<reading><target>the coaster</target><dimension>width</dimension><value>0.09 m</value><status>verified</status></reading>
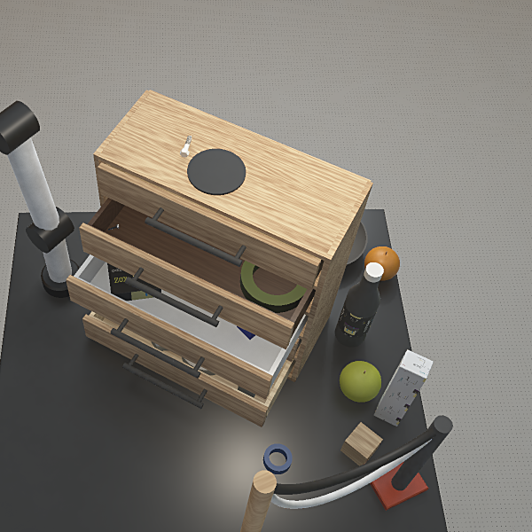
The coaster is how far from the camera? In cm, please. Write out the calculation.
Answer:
Actual span ≈ 9.0 cm (from the question)
Edges: (187, 168), (245, 175)
Apparent span = √((245 - 187)² + (175 - 168)²) = 58 px
Focal length ≈ 780 px
Depth = focal length · actual span / apparent span = 780 · 9.0 / 58 = 121.0 cm
